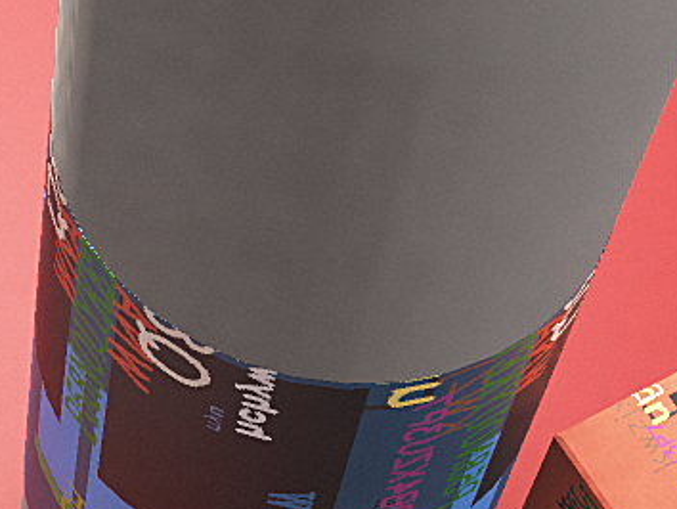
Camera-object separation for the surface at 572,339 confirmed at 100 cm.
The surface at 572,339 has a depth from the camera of 100 cm.
